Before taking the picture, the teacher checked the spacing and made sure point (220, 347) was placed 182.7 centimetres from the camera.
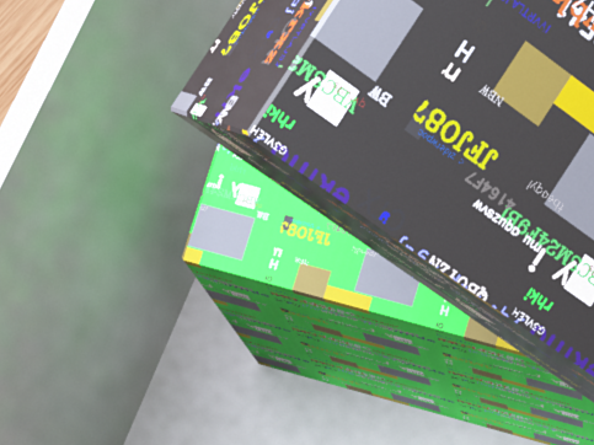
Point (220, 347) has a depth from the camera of 182.7 centimetres.
